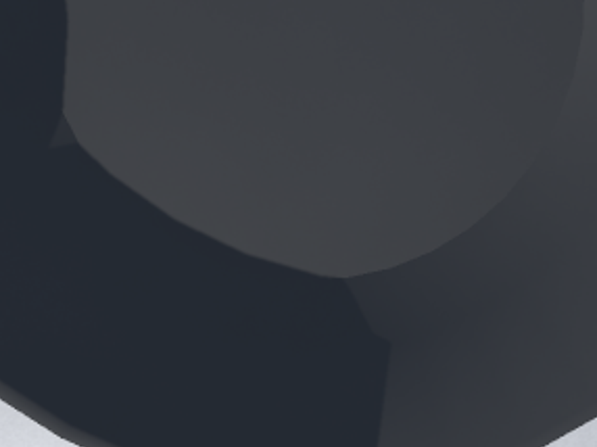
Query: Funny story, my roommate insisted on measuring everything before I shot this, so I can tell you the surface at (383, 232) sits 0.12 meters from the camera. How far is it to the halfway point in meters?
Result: 0.06 meters.
